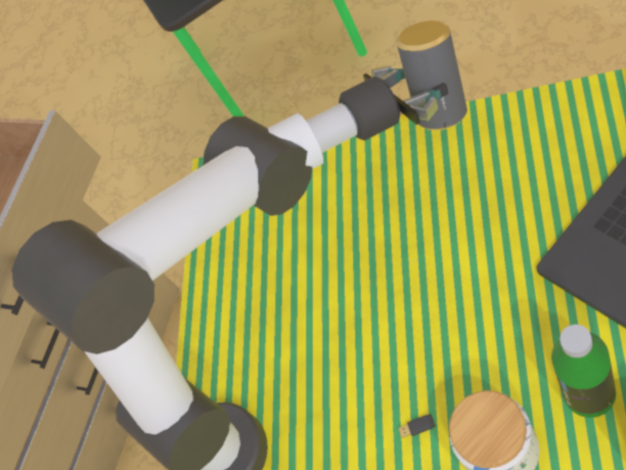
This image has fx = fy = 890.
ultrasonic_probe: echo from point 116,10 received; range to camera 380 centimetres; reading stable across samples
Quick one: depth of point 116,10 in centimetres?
380 centimetres
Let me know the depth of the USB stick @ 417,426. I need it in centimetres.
139.3 centimetres
